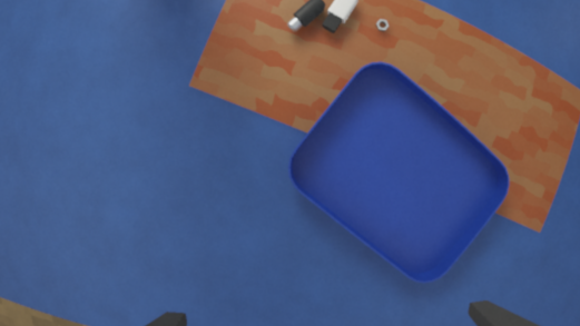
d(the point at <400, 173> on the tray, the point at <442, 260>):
122 mm.
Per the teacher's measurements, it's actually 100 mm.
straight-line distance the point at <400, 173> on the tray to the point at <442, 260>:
100 mm.
